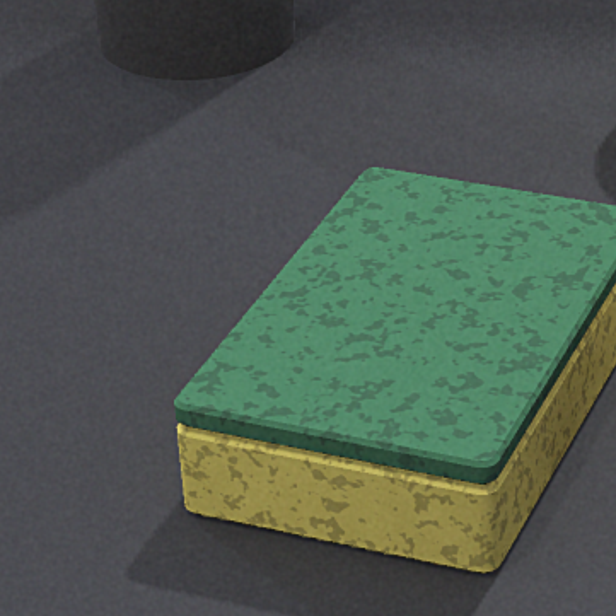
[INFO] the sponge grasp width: 8.5 cm.
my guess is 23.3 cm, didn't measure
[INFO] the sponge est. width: 8.5 cm.
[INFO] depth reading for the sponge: 53.7 cm.
